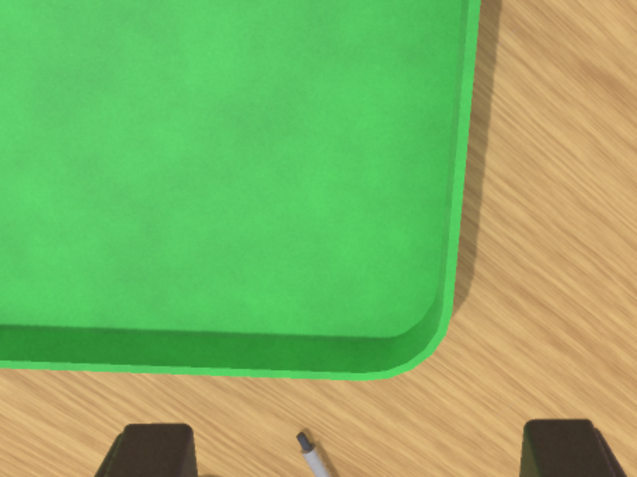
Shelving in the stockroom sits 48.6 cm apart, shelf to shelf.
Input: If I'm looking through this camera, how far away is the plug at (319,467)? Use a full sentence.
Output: The plug at (319,467) sits 50.6 cm from the camera.
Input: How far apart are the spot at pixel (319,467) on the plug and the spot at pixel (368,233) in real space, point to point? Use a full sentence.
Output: The straight-line distance between the spot at pixel (319,467) on the plug and the spot at pixel (368,233) is 15.4 cm.
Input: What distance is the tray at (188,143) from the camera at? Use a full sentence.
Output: Relative to the camera, the tray at (188,143) sits at a depth of 43.1 cm.
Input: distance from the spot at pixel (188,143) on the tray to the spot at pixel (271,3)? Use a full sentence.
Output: The segment joining the spot at pixel (188,143) on the tray and the spot at pixel (271,3) has a length of 8.1 cm.
